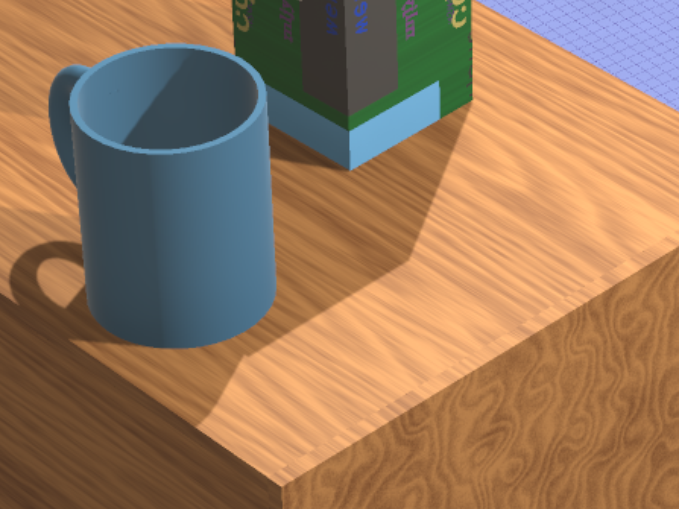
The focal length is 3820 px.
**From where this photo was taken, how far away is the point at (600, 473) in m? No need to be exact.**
Approximately 1.5 m.

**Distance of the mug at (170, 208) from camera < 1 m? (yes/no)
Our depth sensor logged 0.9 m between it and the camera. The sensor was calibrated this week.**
yes

